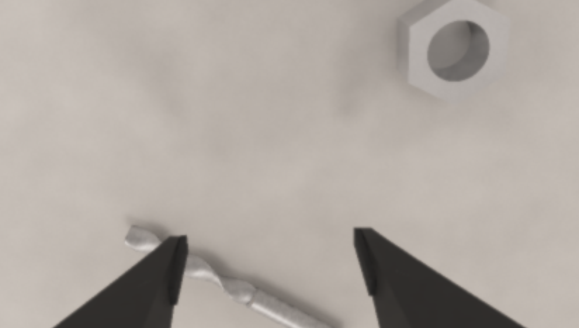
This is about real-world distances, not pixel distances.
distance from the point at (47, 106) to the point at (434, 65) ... 5.6 in
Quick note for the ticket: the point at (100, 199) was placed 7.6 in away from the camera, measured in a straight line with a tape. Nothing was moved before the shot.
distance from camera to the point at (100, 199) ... 7.6 in
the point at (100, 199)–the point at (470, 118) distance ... 5.3 in
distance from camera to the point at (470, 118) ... 7.4 in
